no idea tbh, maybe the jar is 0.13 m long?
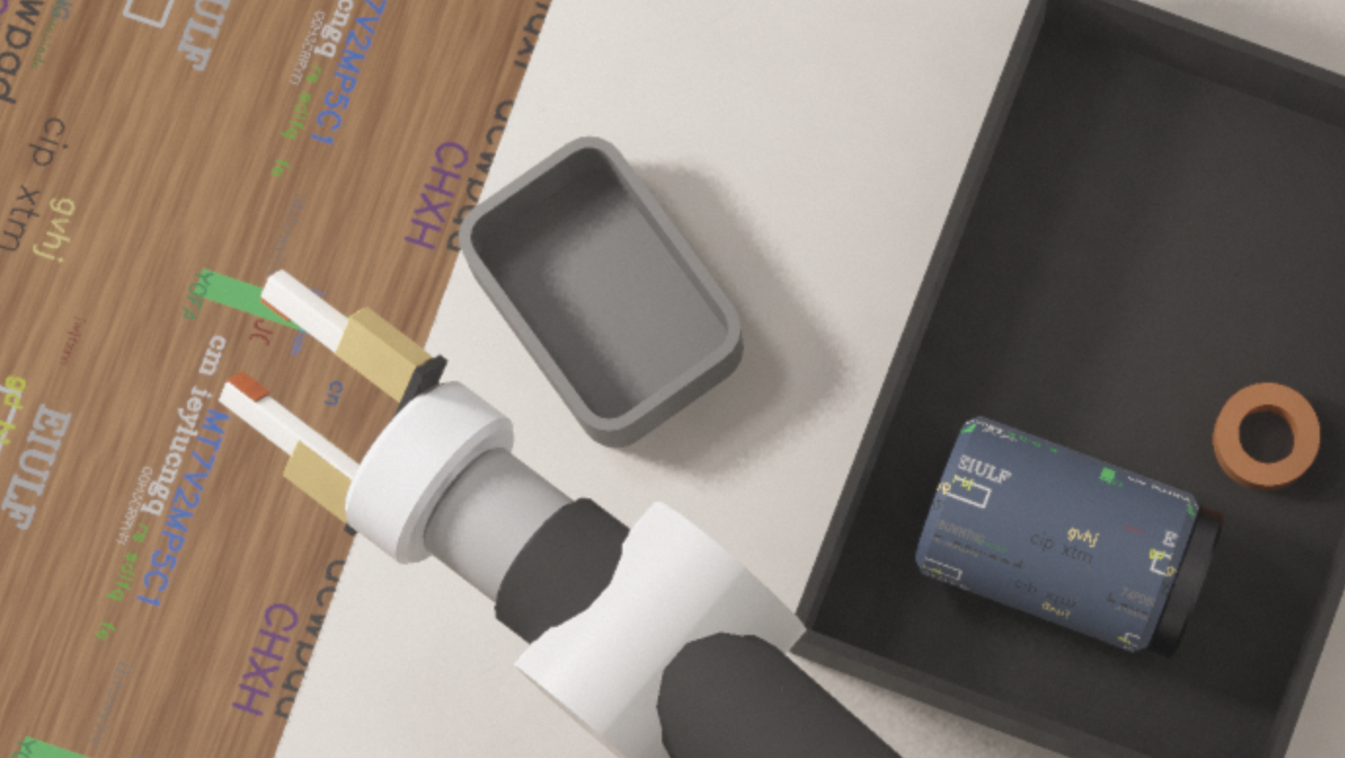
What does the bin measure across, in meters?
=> Edge to edge, the bin spans 0.11 m.
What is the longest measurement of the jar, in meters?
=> The true length of the jar, not its pixel size, is 0.14 m.
